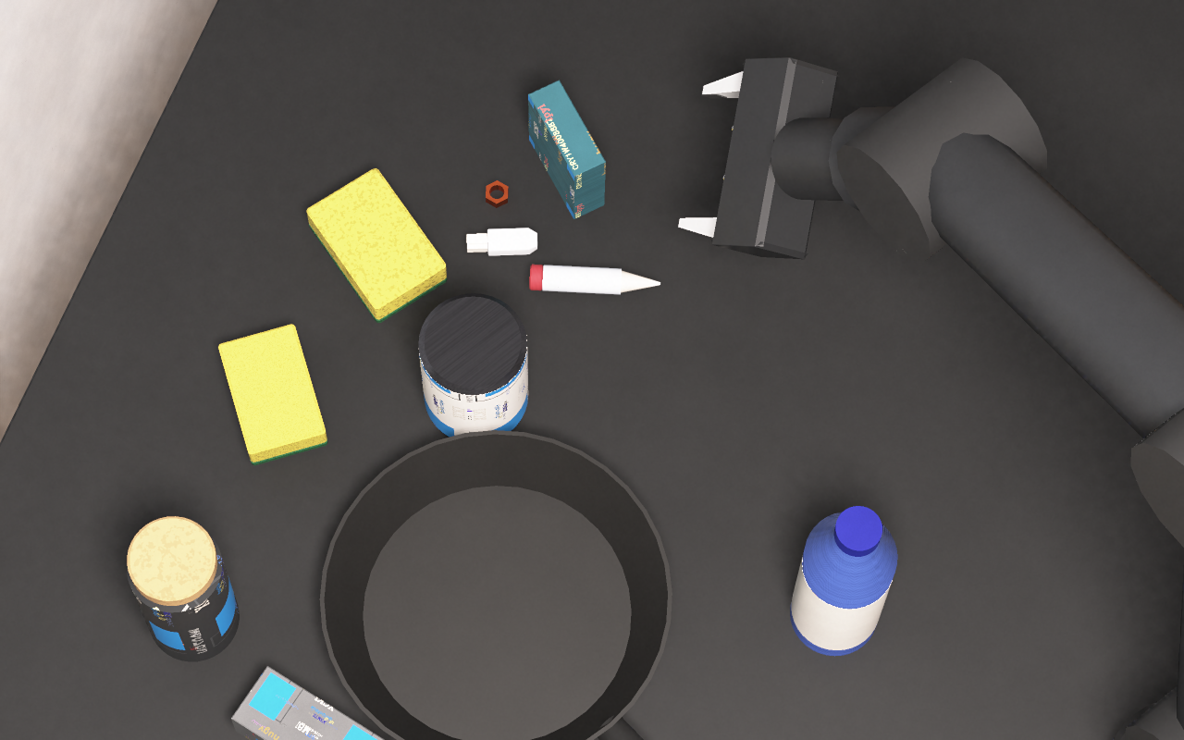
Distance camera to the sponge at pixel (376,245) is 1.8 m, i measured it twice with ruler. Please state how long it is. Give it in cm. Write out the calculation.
Distance ≈ 180.0 cm (as stated)
Opposite edges: (338, 189), (415, 300)
Span in the image = √((415 − 338)² + (300 − 189)²) = 135 px
Focal length ≈ 3190 px
True span = distance × span in the image / focal length = 180.0 × 135 / 3190 = 7.6 cm
